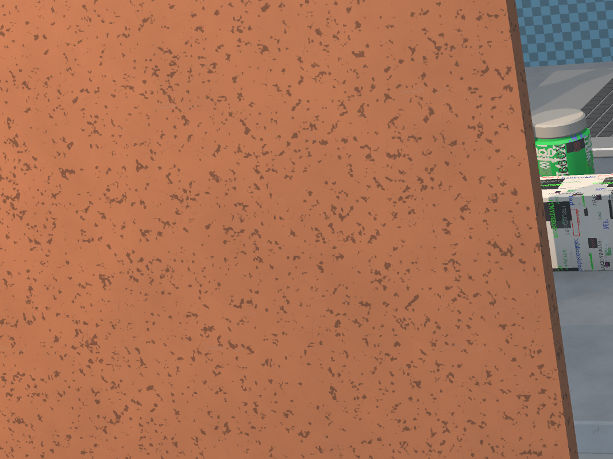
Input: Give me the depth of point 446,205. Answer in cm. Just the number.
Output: 127
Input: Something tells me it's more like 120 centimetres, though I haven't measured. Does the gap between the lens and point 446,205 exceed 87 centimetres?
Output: Yes.
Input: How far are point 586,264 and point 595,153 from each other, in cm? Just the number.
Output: 37
